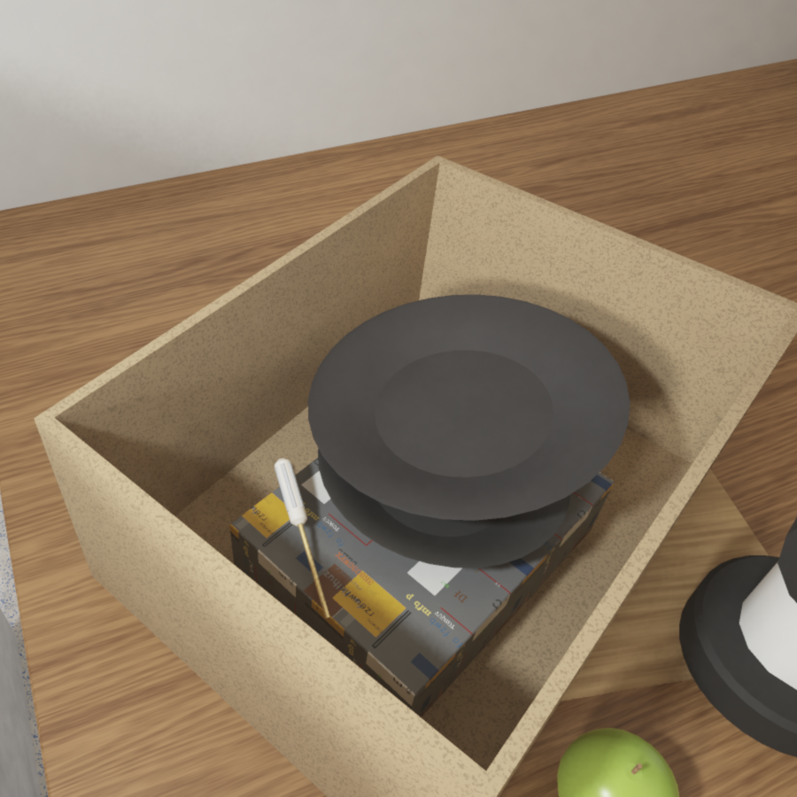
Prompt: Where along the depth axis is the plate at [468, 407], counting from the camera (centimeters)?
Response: 52.8 centimetres

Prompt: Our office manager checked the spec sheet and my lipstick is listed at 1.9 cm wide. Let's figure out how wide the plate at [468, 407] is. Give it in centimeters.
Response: 20.9 centimetres

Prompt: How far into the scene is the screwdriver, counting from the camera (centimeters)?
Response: 48.4 centimetres

